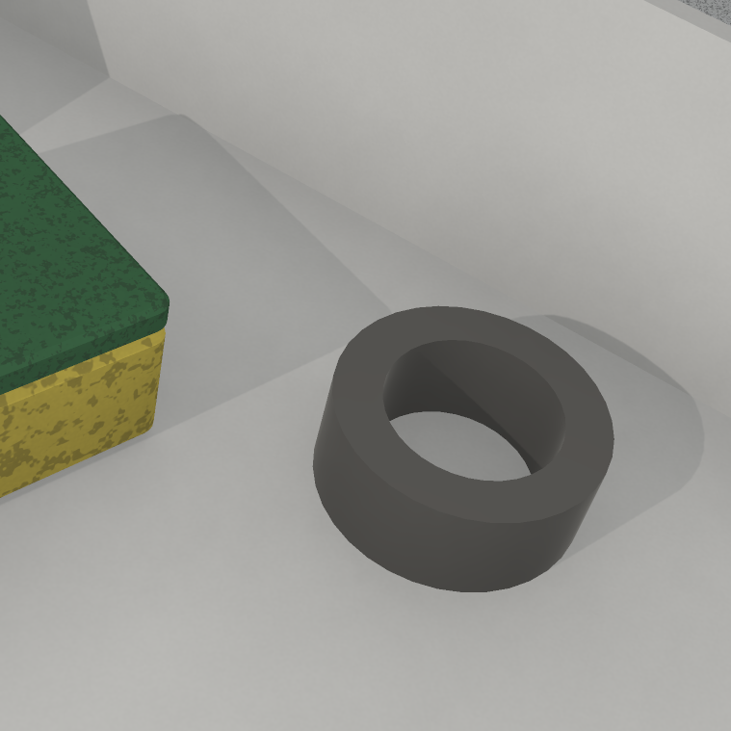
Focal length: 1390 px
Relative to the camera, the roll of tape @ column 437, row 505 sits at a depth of 219 millimeters.
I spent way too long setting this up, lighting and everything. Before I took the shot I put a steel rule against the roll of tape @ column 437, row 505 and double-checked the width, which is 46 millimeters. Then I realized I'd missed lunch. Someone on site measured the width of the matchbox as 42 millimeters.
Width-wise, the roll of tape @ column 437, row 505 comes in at 46 millimeters.
